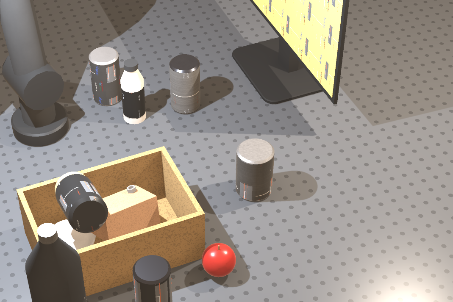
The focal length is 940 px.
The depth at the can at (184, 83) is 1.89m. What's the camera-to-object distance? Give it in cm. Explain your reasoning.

Distance from the camera = 189.0 cm (from the question)
No estimate is needed, so the answer is 189.0 cm.
